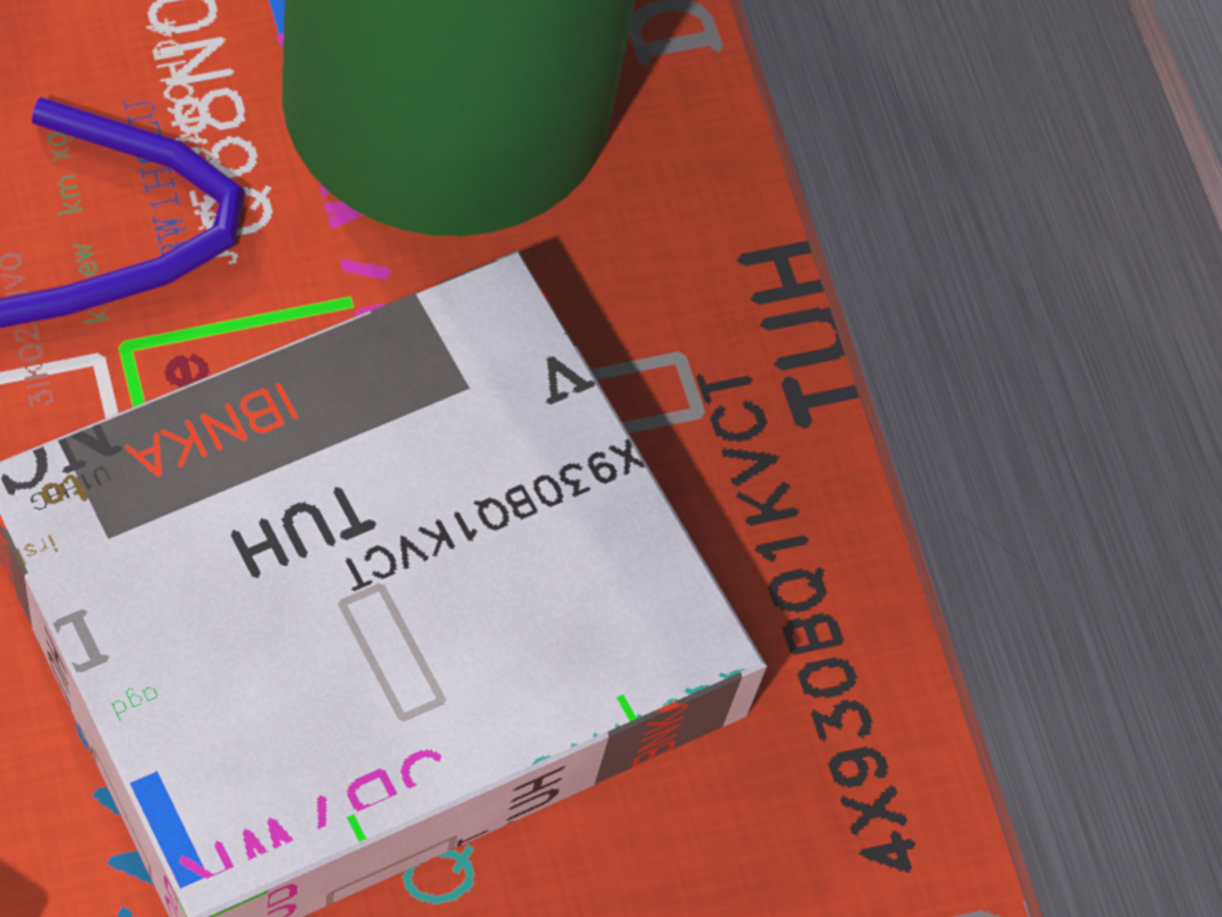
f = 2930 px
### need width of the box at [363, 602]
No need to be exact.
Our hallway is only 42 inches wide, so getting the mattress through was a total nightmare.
5 inches.

